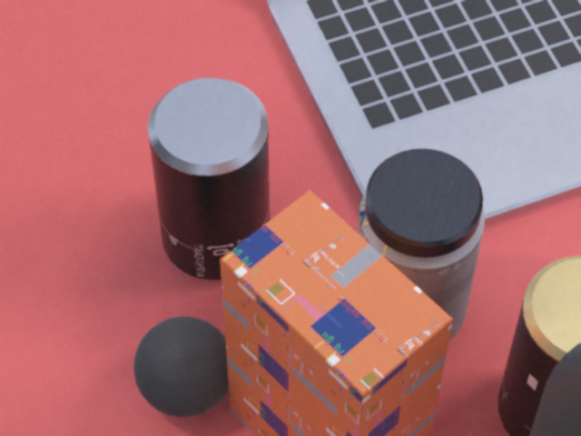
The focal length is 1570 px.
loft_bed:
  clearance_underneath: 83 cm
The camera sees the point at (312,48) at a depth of 102.3 cm.
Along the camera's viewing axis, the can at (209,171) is 84.2 cm out.
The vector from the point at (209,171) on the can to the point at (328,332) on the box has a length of 14.9 cm.
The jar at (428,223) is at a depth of 82.1 cm.
